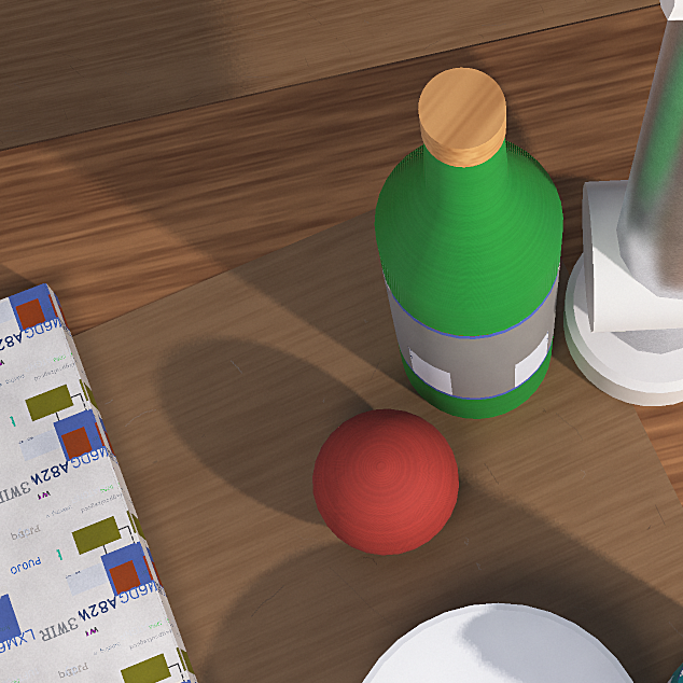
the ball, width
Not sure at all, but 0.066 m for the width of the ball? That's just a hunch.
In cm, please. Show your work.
Depth: about 83.5 cm
Edges: (312, 481), (458, 481)
Size in the image = 458 - 312 = 146 px
Focal length: about 1800 px
True size = depth * size in the image / focal length = 83.5 * 146 / 1800 = 6.8 cm
